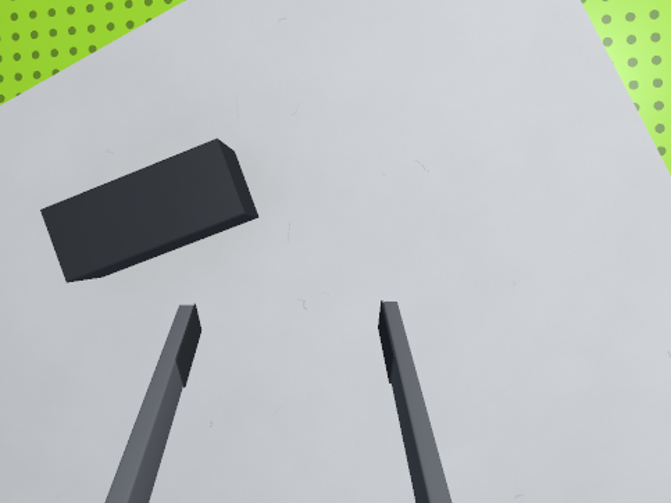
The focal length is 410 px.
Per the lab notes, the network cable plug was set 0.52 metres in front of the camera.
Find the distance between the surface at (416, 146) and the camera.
In camera coordinates, the surface at (416, 146) has a depth of 0.175 metres.
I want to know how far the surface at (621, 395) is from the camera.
The surface at (621, 395) sits 0.175 metres from the camera.
